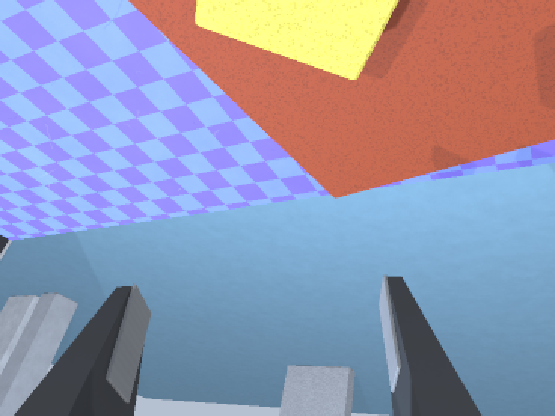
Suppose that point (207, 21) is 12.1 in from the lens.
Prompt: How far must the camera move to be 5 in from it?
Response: 7.1 in

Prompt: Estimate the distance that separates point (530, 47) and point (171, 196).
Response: 17.3 in

